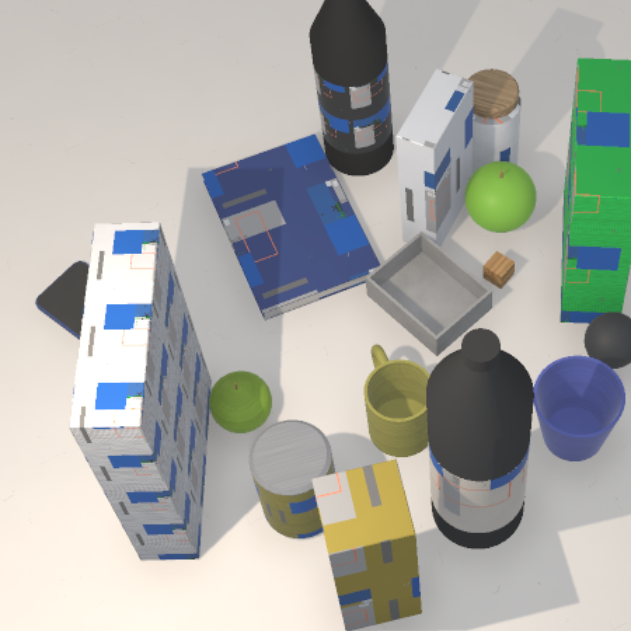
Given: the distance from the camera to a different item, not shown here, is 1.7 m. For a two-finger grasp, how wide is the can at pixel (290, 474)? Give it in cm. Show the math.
Depth ≈ 126.5 cm
Edge pixels: (256, 489), (334, 469)
Span in the image = √((334 - 256)² + (489 - 469)²) = 81 px
Focal length ≈ 1430 px
Physical span = depth × span in the image / focal length = 126.5 × 81 / 1430 = 7.2 cm
